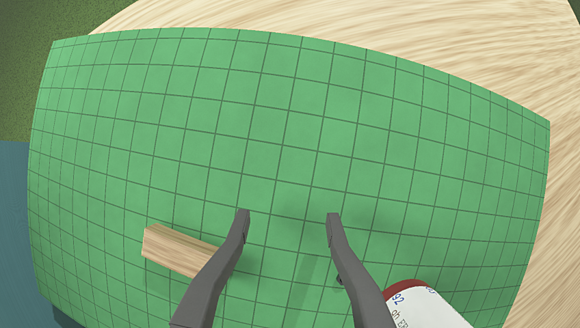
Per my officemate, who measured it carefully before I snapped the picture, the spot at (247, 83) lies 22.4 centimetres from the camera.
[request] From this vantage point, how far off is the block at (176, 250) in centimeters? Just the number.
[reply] 20
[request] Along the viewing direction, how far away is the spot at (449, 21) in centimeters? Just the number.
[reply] 22
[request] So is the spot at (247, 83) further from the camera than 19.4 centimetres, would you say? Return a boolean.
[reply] True
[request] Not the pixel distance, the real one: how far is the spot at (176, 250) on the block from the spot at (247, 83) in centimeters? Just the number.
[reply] 16.8
